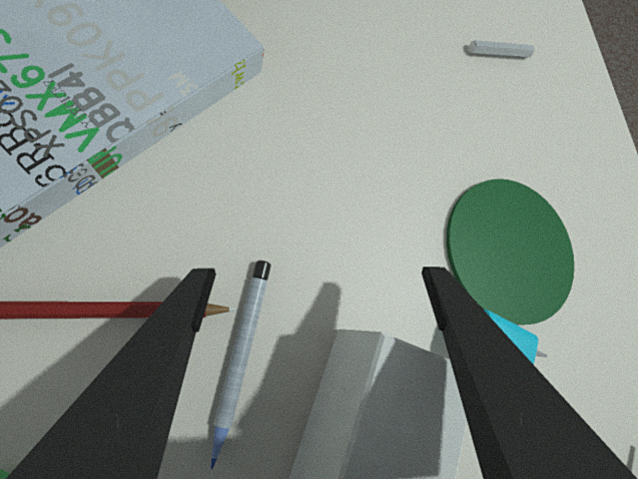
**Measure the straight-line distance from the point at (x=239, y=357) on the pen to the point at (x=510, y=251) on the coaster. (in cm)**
17.7

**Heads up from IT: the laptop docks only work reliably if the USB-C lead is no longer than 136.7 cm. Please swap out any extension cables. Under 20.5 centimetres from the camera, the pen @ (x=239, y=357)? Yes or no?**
yes

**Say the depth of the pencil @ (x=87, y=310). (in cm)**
15.3

